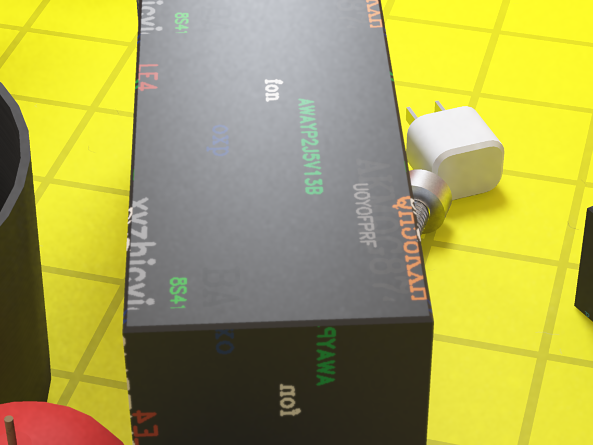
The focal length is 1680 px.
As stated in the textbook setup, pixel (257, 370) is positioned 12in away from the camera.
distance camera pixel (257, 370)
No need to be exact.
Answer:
Depth: 12in.
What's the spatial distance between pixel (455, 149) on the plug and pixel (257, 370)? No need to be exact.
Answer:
Straight line: 14in.
